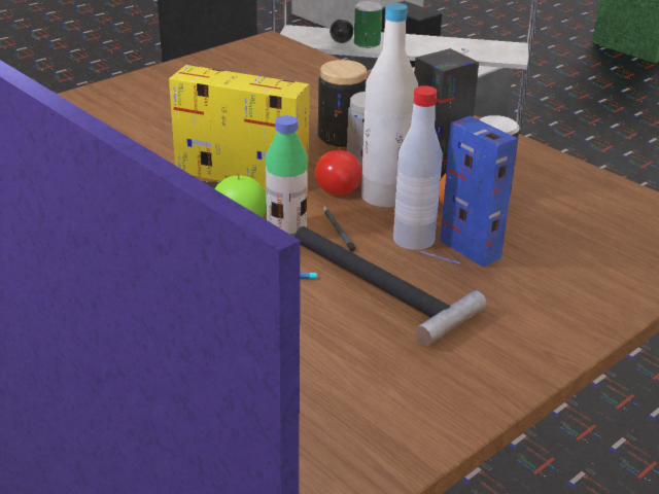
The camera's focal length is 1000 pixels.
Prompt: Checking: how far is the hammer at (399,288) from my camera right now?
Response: About 1298 mm.

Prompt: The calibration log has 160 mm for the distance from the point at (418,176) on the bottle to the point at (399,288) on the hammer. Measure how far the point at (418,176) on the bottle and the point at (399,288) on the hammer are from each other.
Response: It comes to 160 mm.

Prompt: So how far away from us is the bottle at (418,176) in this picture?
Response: That's 1326 mm.

